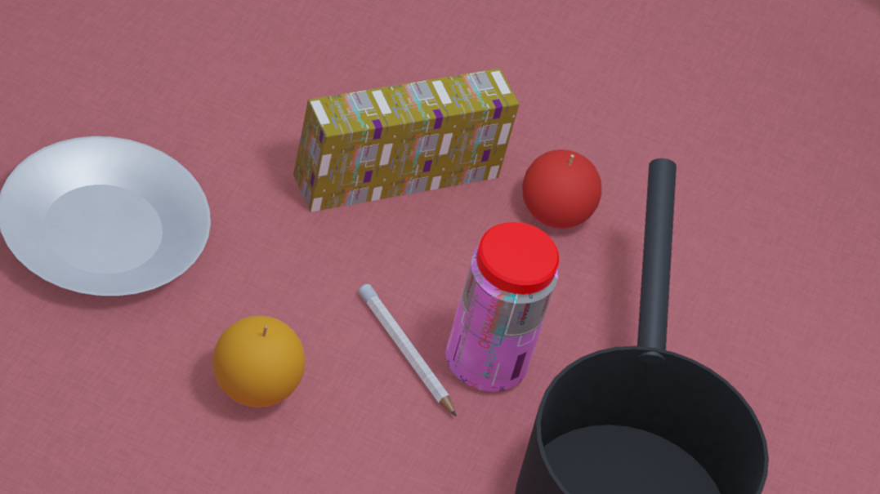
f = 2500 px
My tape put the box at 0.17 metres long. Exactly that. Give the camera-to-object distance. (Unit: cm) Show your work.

Actual span = 17.0 cm, as given
Edges: (296, 157), (514, 121)
Span in pixels = sqrt((514 - 296)^2 + (157 - 121)^2) = 221 px
Distance from the camera = focal length * actual span / span in pixels = 2500 * 17.0 / 221 = 192.3 cm
